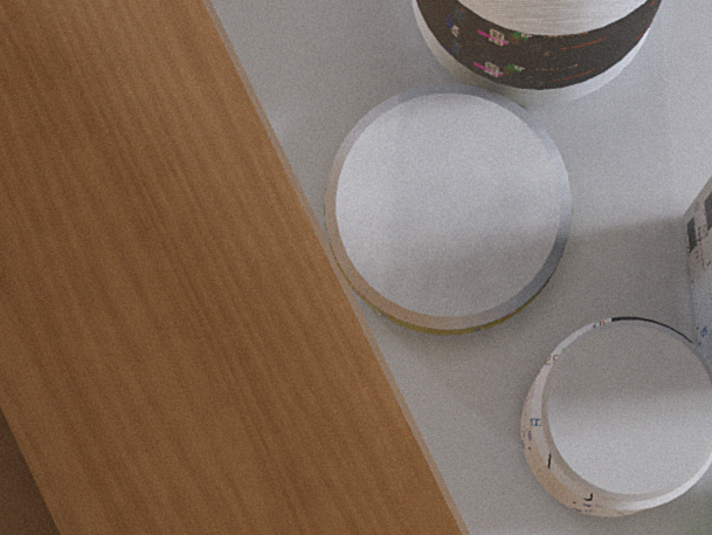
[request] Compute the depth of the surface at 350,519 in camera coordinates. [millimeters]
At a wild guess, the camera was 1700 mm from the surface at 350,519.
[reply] 1970 mm
